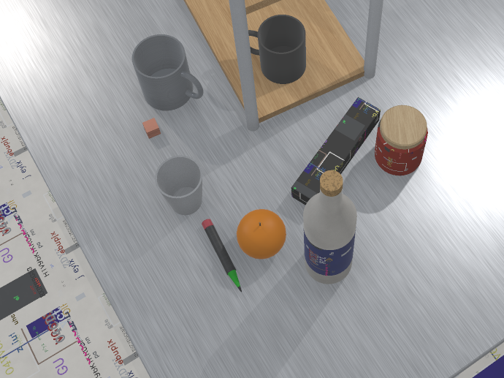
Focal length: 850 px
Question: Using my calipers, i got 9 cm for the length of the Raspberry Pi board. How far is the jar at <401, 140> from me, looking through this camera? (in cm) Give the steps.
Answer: True span ≈ 12.1 cm
Edge pixels: (396, 175), (406, 105)
Apparent span = √((406 − 396)² + (175 − 105)²) = 71 px
Depth = focal length × true span ÷ apparent span = 850 × 12.1 ÷ 71 = 144.9 cm
